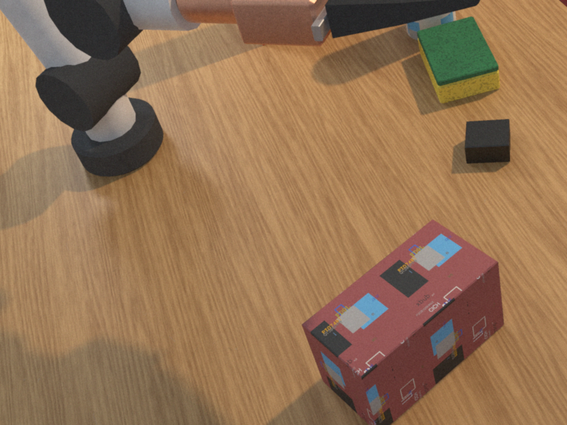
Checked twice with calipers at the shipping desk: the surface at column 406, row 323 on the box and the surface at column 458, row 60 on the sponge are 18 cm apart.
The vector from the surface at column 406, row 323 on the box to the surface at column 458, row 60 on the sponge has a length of 18 cm.
